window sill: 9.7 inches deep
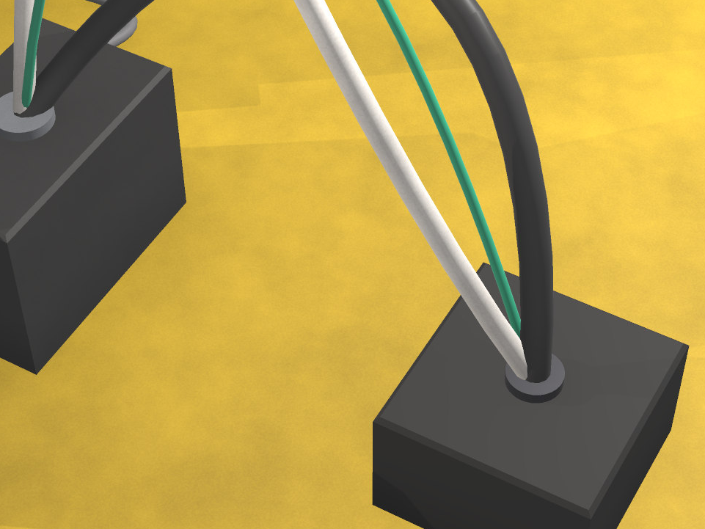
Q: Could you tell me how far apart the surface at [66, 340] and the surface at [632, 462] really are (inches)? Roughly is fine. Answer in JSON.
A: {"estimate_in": 10}
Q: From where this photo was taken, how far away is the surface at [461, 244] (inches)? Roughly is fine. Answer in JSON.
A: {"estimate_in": 32}
